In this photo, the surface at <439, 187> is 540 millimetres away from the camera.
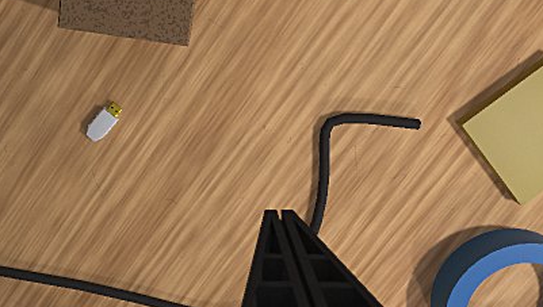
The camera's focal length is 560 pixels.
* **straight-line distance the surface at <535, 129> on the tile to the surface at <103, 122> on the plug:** 374 millimetres
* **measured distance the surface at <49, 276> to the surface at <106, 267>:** 53 millimetres
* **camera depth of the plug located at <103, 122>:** 476 millimetres
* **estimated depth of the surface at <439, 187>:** 540 millimetres
